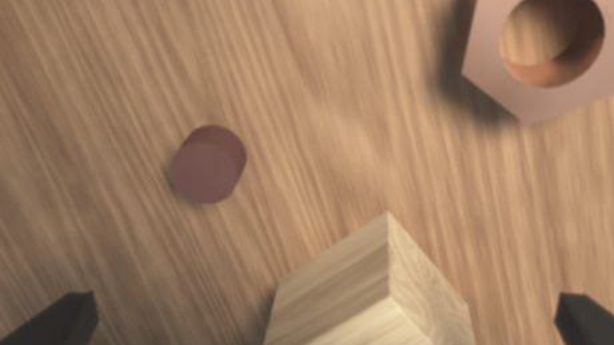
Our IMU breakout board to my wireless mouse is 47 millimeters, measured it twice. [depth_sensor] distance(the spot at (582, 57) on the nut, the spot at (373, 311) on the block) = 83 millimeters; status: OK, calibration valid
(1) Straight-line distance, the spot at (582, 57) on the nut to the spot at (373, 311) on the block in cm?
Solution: 8.3
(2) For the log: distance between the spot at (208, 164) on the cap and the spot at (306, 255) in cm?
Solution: 4.9
